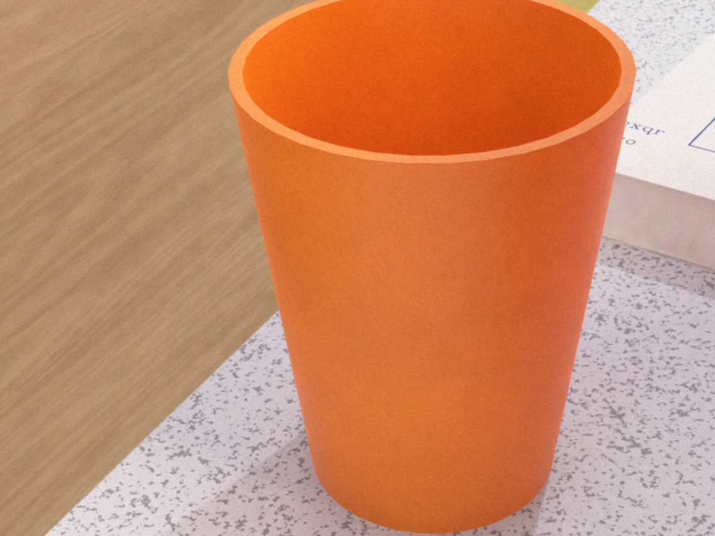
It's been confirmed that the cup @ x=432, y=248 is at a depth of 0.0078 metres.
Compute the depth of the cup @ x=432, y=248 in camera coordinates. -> It looks closer to 0.298 metres, so I'd double-check that 0.0078 metres.
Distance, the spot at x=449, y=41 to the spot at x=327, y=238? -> Approximately 0.077 metres
